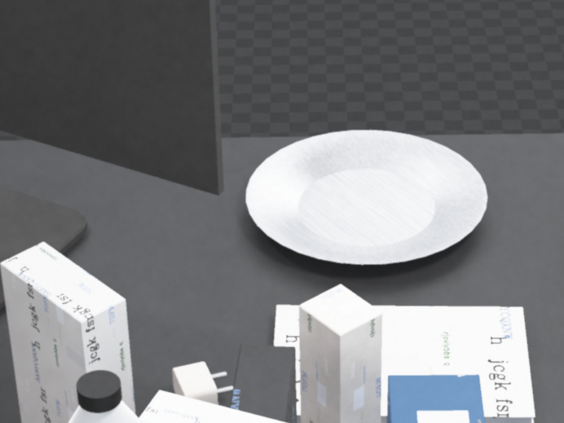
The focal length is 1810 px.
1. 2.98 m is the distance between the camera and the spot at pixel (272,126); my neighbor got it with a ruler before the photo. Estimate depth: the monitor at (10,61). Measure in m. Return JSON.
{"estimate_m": 1.24}
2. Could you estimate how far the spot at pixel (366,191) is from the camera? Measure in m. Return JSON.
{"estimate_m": 1.42}
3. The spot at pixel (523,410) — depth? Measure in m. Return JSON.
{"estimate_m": 1.19}
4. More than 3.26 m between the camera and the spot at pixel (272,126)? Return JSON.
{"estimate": false}
